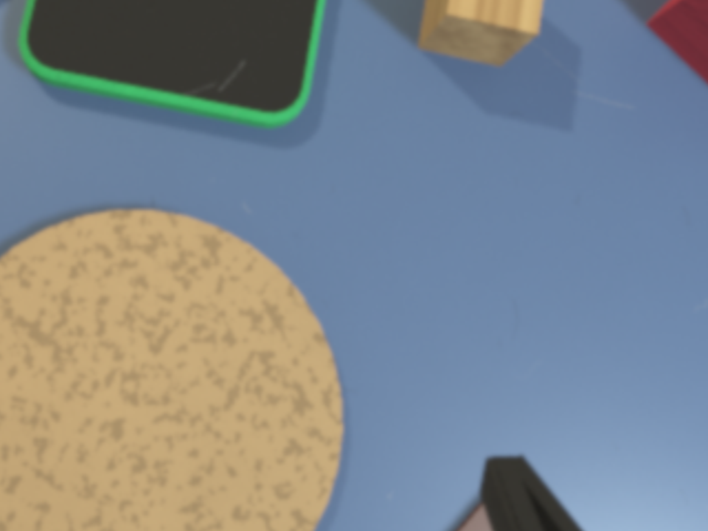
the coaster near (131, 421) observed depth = 8.4 inches
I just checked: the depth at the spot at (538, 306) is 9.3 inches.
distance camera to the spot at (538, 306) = 9.3 inches
